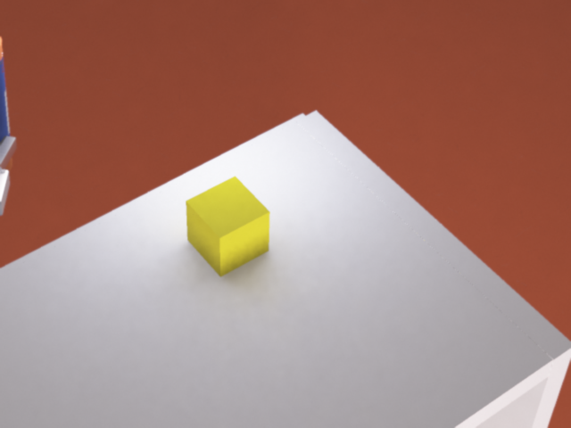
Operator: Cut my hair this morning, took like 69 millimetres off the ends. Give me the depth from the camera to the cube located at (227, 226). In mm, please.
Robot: That's 745 millimetres.
